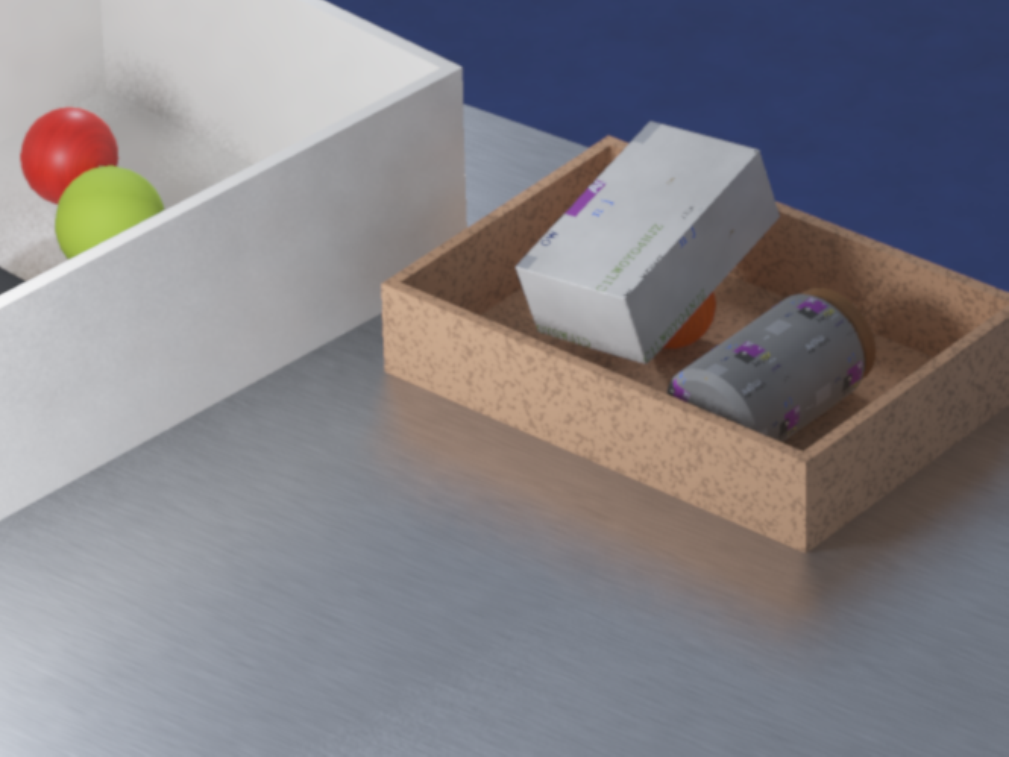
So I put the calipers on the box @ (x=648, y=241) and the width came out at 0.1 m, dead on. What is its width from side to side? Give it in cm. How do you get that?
Real size = 10.0 cm (given)
Answer: 10.0 cm
